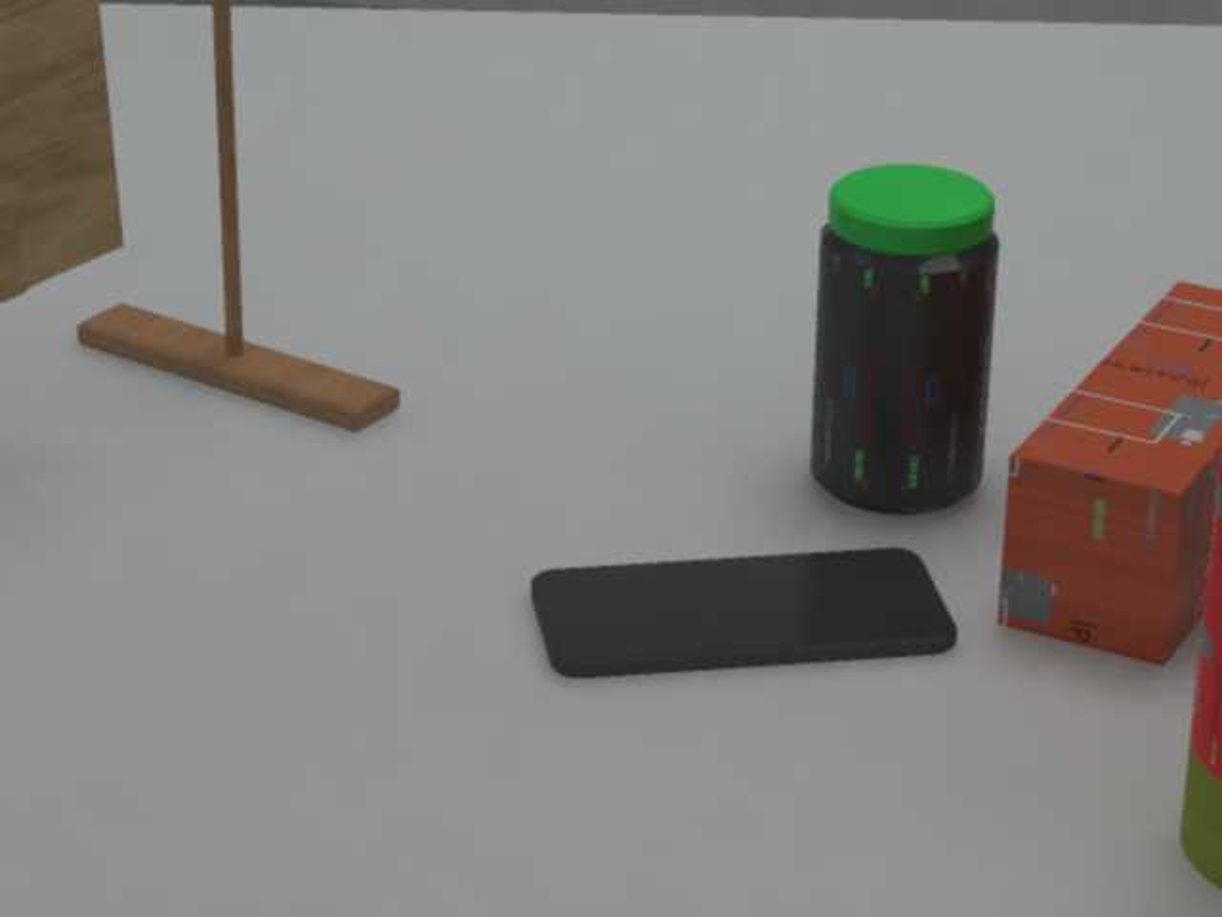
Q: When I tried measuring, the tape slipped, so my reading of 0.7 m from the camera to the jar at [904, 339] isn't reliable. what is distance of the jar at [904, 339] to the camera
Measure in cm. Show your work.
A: Physical span ≈ 14.3 cm
Edges: (897, 514), (912, 165)
Span in pixels = √((912 - 897)² + (514 - 165)²) = 349 px
Focal length ≈ 3330 px
Distance from the camera = focal length × physical span / span in pixels = 3330 × 14.3 / 349 = 136.4 cm
